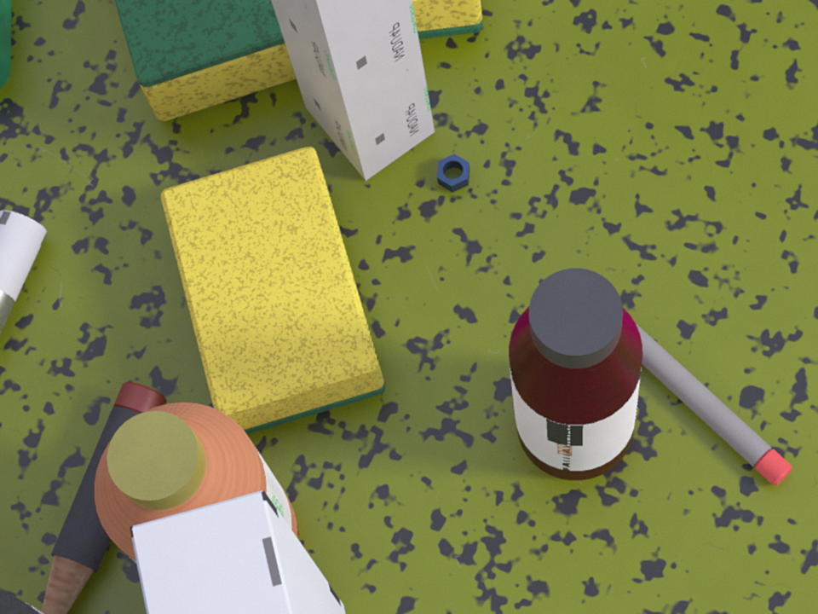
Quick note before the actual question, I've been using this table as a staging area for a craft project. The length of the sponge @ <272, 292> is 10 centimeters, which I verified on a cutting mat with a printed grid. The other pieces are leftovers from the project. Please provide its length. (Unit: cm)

10 centimeters

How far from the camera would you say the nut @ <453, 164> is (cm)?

67.3 centimeters

